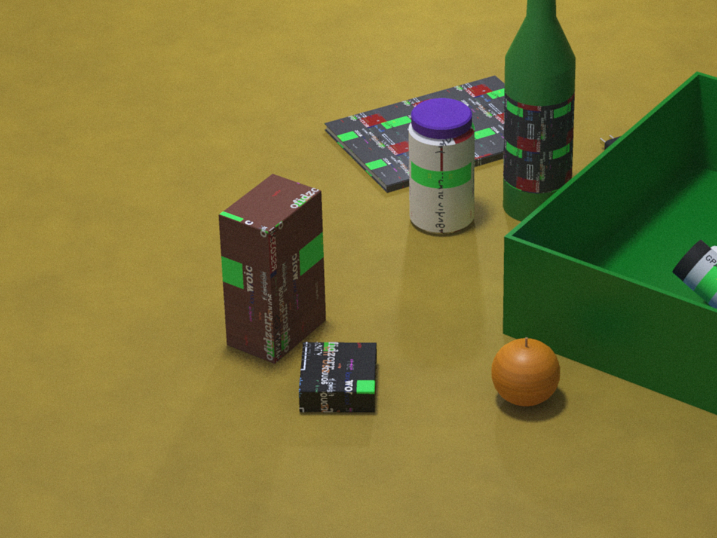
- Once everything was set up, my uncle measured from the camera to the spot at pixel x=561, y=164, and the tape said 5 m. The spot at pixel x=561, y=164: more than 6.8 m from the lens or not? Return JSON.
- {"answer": false}
